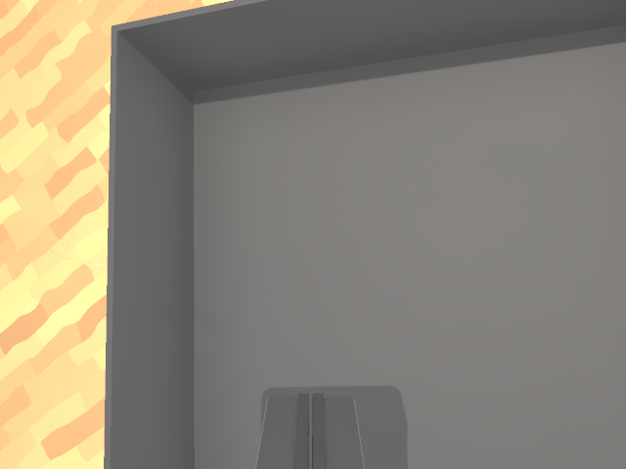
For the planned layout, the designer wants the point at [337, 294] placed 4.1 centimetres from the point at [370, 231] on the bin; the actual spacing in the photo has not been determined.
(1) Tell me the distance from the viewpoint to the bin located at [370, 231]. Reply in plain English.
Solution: The camera sees the bin located at [370, 231] at a depth of 20.7 centimetres.
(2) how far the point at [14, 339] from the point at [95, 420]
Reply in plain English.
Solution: Measured in 3D, the distance from the point at [14, 339] to the point at [95, 420] is 7.8 centimetres.
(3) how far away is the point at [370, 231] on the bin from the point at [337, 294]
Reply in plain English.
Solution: The direct distance between the point at [370, 231] on the bin and the point at [337, 294] works out to 3.6 centimetres.
